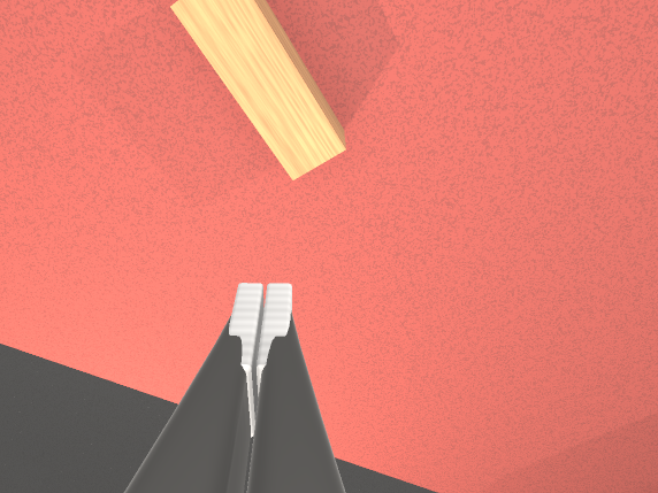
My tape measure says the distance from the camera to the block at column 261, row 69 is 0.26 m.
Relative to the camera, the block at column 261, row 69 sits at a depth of 0.26 m.
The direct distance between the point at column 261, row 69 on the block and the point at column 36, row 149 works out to 0.2 m.
